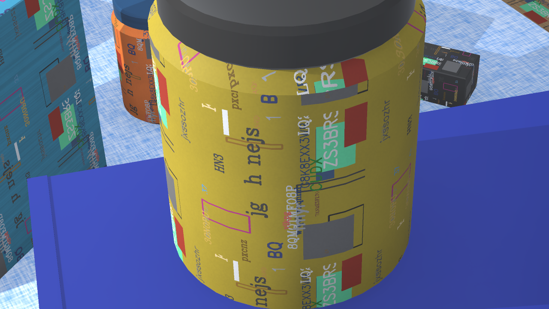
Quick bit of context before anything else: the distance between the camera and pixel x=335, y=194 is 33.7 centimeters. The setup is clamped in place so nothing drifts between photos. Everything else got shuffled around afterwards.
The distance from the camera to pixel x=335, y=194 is 33.7 centimeters.
